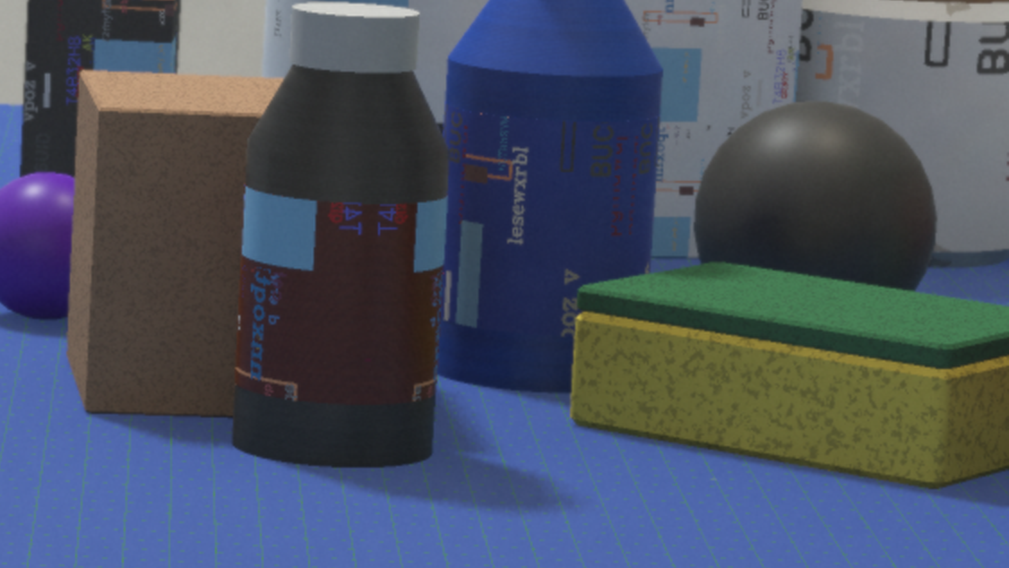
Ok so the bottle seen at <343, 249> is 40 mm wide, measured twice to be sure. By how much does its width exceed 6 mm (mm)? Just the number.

34

